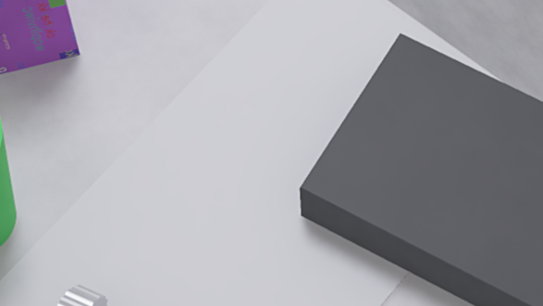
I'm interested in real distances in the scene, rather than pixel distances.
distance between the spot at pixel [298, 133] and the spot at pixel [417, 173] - 104 millimetres
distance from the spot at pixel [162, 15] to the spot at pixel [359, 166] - 205 millimetres
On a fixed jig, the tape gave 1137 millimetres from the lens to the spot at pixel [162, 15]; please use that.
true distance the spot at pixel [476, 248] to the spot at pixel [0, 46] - 352 millimetres
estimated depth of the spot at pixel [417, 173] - 1020 millimetres
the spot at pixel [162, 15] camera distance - 1137 millimetres
